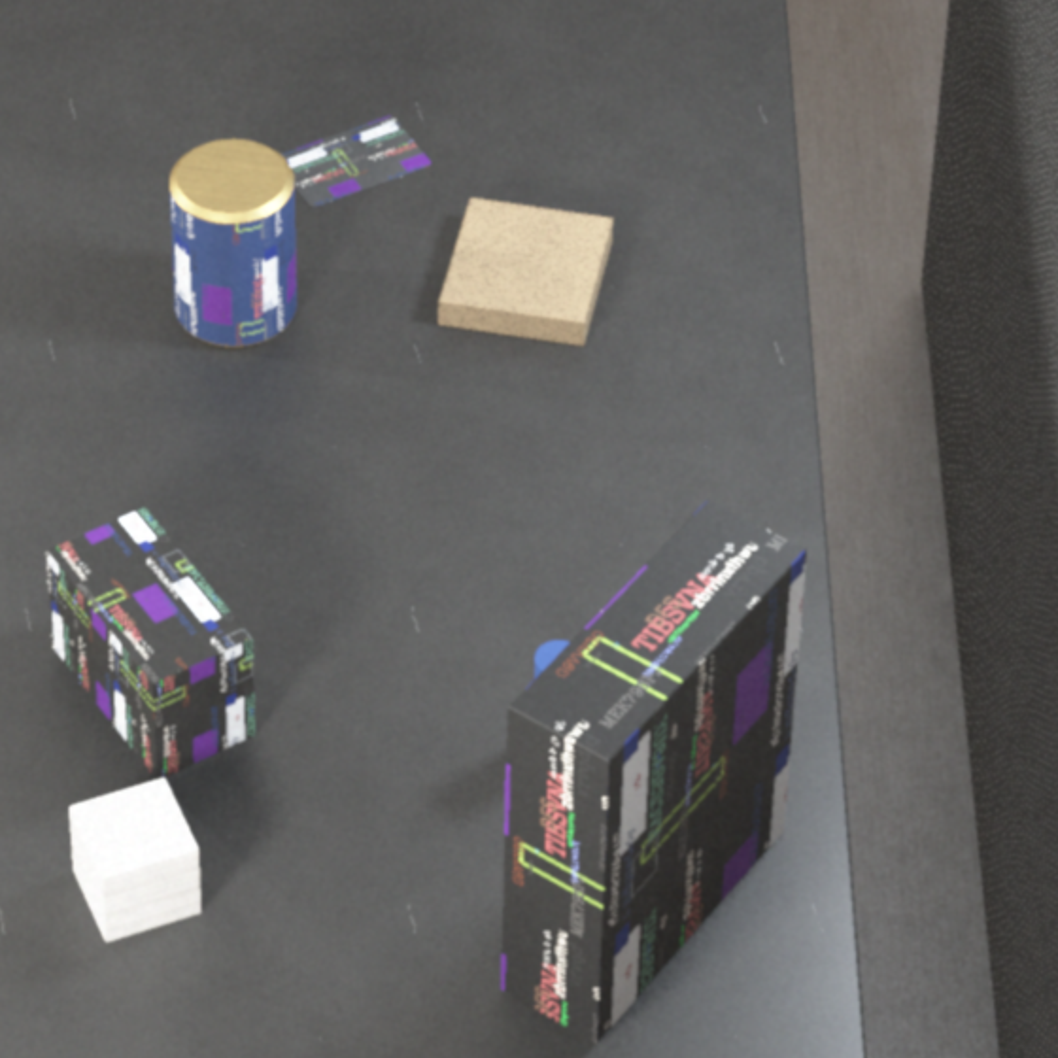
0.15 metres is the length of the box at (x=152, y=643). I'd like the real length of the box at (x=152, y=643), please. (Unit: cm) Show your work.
Physical size = 15.0 cm (from the question)
Answer: 15.0 cm
